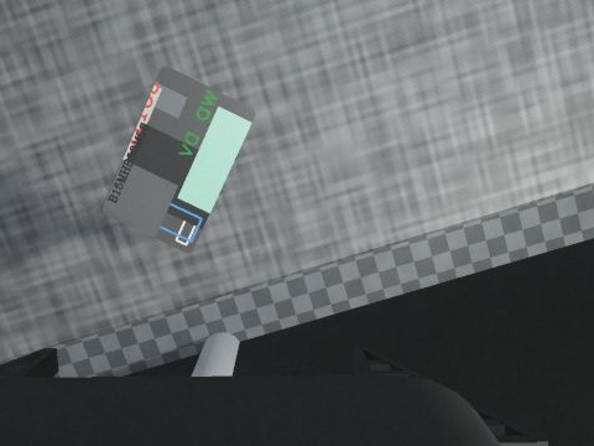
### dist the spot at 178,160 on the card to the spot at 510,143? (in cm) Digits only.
17.6

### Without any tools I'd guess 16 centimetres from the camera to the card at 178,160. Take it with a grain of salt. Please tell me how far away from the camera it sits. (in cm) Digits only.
24.2

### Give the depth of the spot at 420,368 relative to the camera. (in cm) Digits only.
72.2

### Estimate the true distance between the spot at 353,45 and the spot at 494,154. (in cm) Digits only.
9.4

